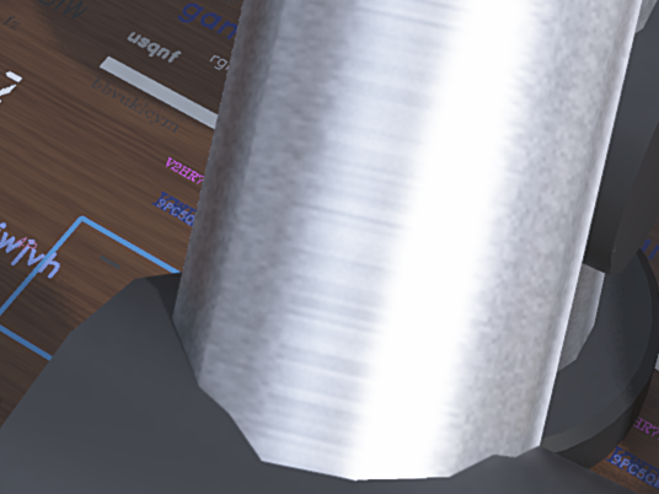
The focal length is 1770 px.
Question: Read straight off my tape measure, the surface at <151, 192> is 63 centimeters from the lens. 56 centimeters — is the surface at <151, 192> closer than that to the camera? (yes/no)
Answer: No

